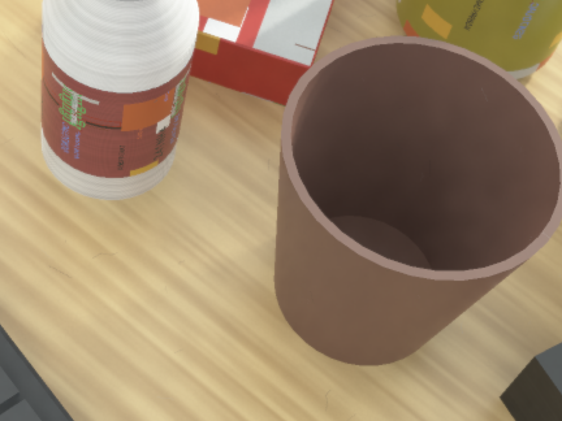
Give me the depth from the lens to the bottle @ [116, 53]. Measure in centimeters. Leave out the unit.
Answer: 36.2
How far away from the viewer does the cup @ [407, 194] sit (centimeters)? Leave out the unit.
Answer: 42.6
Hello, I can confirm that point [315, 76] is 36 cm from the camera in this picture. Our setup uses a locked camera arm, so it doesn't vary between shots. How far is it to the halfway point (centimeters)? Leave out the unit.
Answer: 18
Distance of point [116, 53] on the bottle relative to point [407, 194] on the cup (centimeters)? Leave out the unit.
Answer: 12.4
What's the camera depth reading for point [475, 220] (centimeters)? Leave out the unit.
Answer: 40.3
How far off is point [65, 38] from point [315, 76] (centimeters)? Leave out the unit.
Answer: 7.9
